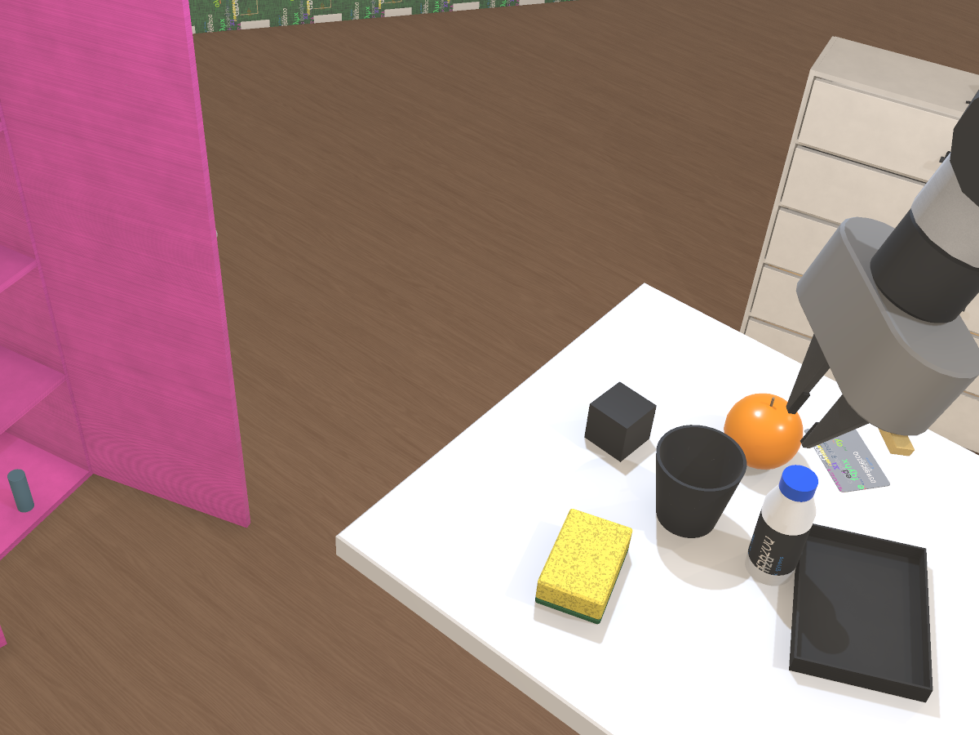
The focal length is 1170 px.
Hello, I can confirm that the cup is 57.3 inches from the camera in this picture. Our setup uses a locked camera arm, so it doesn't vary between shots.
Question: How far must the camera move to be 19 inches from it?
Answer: 38.3 inches

